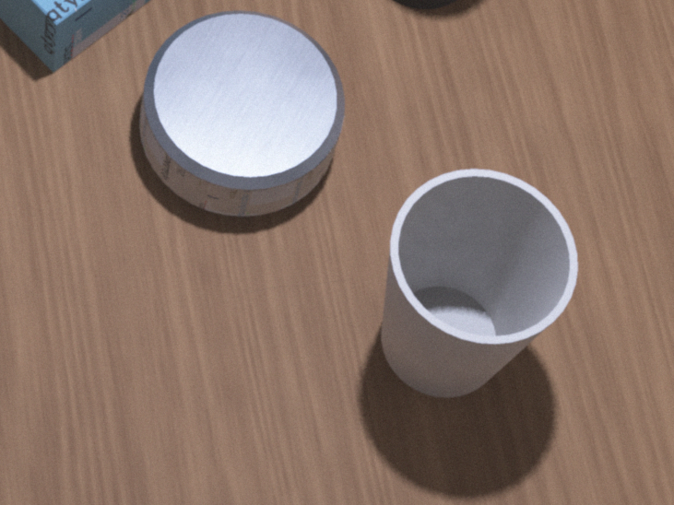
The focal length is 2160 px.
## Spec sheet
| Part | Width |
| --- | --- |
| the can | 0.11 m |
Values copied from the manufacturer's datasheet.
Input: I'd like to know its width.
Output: 0.11 m.
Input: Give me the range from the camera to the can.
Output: 1.187 m.
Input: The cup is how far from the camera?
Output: 1.18 m.
